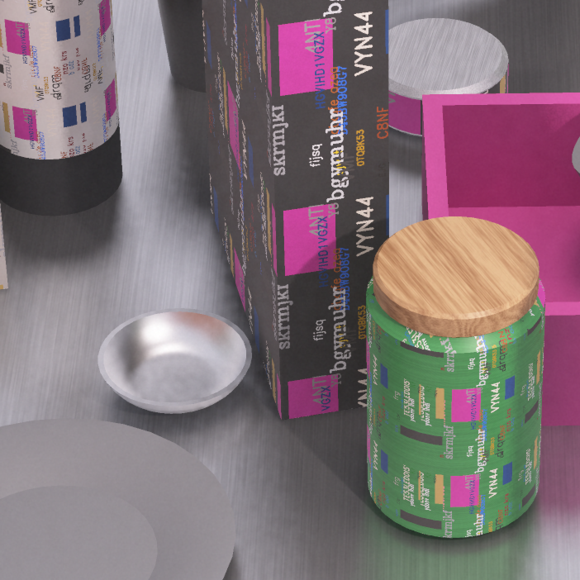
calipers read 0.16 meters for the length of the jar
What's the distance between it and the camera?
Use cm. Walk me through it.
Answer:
True size ≈ 16.0 cm (given)
Opposite edges: (455, 216), (455, 537)
Size in pixels = 537 - 216 = 321 px
Focal length ≈ 3180 px
Distance from the camera = focal length · true size / size in pixels = 3180 · 16.0 / 321 = 158.5 cm
